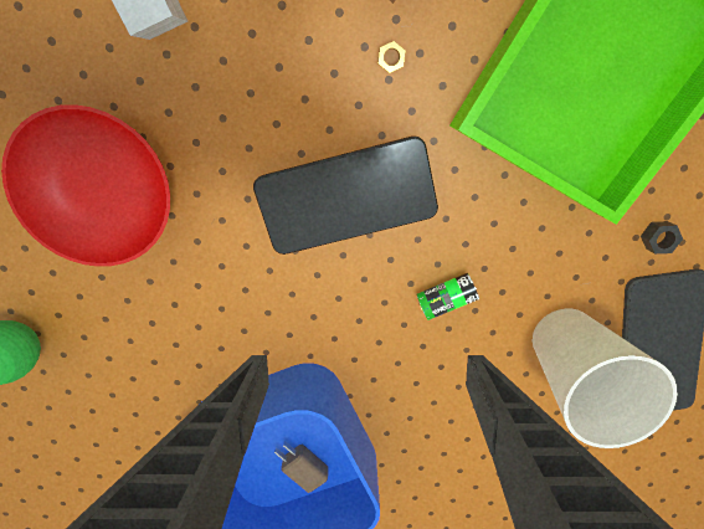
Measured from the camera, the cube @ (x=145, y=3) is 31.3 centimeters away.
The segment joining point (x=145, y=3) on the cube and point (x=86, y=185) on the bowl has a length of 15.9 centimeters.
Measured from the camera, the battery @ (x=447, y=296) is 40.6 centimeters away.
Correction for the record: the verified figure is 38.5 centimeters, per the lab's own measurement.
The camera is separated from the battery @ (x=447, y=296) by 38.5 centimeters.
